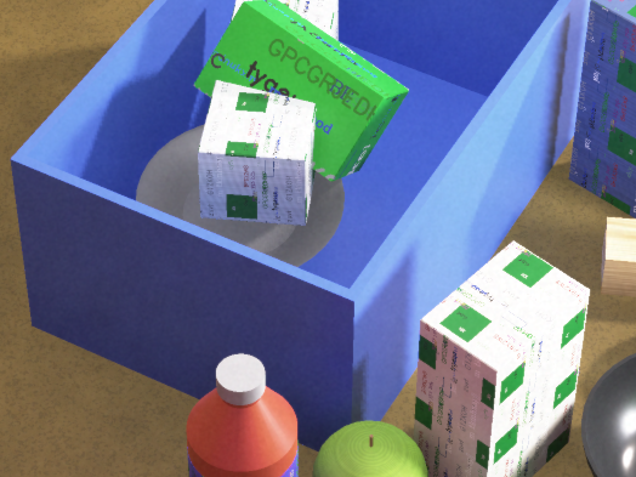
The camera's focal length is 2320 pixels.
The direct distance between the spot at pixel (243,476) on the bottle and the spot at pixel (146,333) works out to 20 centimeters.
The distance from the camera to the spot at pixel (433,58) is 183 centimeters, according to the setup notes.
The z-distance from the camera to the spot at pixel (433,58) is 183 centimeters.
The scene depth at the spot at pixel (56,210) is 156 centimeters.
